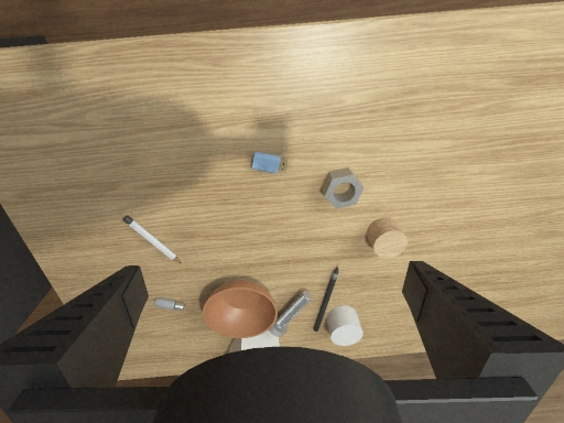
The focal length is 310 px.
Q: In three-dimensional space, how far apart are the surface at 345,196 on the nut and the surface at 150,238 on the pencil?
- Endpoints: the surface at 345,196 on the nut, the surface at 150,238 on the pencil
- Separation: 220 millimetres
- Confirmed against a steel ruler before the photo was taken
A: 220 millimetres
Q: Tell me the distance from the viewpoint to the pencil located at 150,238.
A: 351 millimetres
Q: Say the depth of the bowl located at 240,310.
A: 422 millimetres
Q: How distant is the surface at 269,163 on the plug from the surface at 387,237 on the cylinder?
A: 151 millimetres
